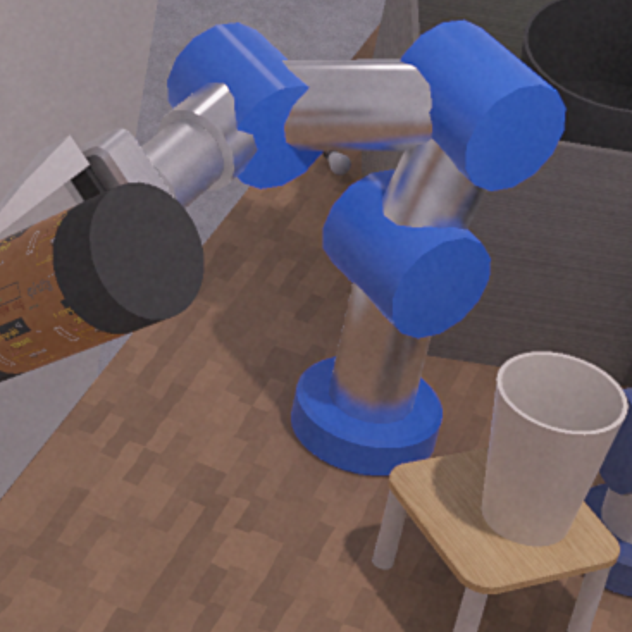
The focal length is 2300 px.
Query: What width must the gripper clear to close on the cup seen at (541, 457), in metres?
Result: 0.08
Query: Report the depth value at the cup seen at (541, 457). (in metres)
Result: 1.55
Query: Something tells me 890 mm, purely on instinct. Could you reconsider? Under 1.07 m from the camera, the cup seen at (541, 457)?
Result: No.
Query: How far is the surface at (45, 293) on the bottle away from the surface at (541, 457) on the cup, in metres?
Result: 0.36
